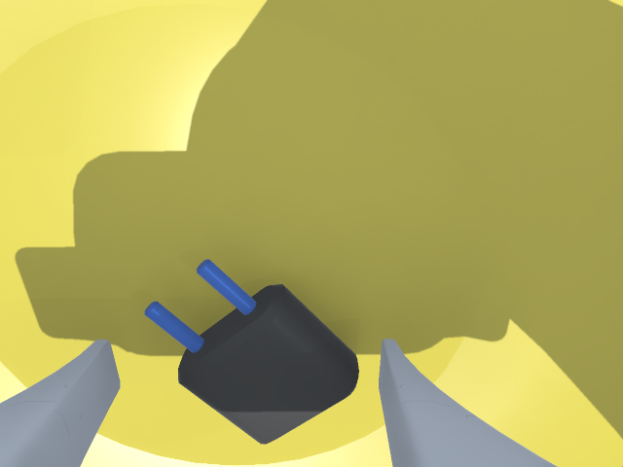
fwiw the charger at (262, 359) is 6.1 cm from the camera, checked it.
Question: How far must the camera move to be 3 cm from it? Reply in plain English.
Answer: Going by the figure you gave, it's 3.1 cm.

